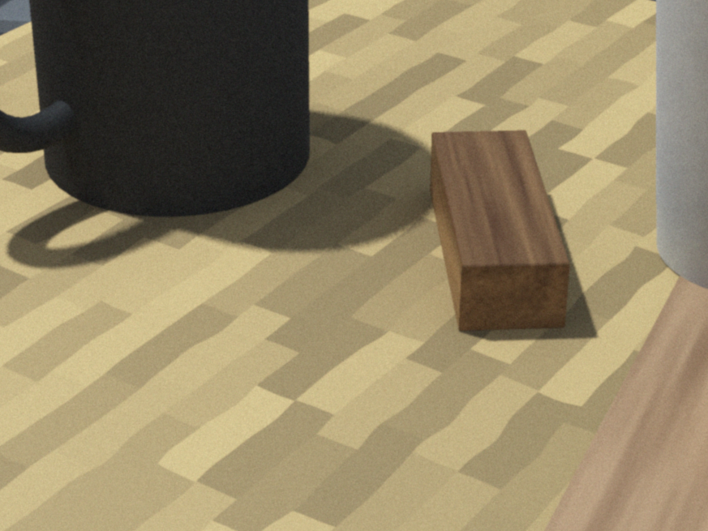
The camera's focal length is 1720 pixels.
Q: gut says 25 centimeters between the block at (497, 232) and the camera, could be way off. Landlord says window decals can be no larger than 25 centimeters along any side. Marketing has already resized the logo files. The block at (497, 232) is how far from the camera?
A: 43.2 centimeters
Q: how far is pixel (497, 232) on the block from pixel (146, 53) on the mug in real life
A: 10.4 centimeters
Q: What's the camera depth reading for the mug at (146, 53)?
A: 45.1 centimeters
